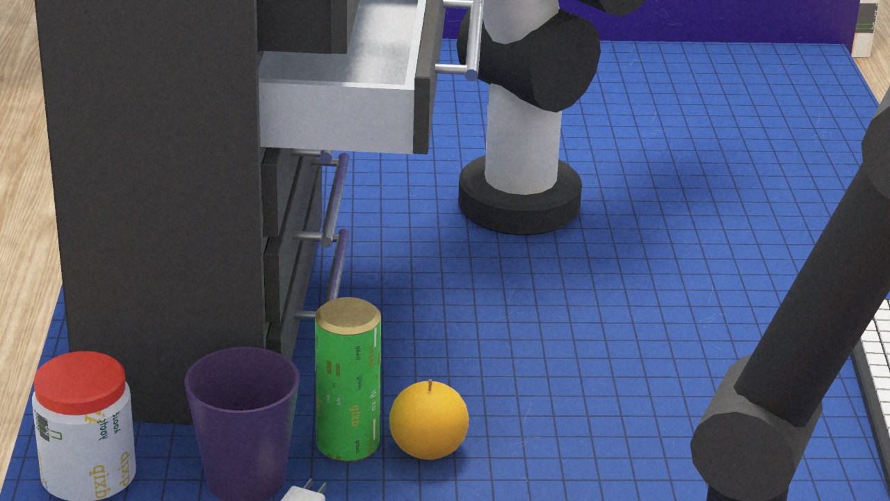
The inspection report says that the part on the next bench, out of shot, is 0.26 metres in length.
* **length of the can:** 0.14 metres
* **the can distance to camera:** 1.37 metres
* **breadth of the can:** 0.05 metres
